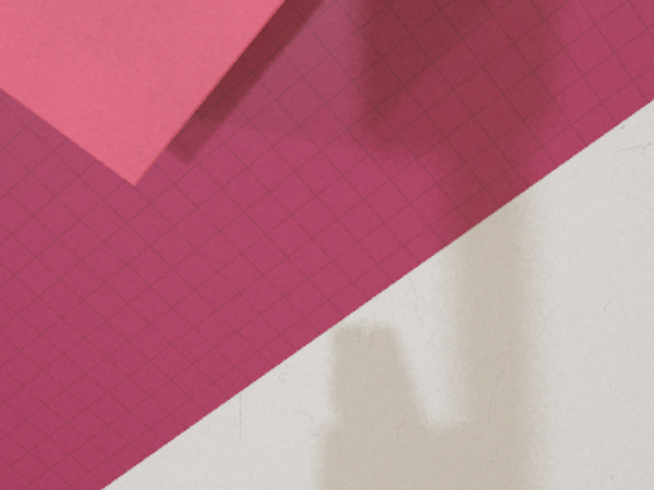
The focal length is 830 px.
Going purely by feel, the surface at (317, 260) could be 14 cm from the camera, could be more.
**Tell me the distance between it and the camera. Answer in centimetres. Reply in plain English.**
The camera sees the surface at (317, 260) at a depth of 22.4 cm.

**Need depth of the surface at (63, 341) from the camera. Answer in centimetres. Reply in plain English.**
The camera is separated from the surface at (63, 341) by 23.3 cm.

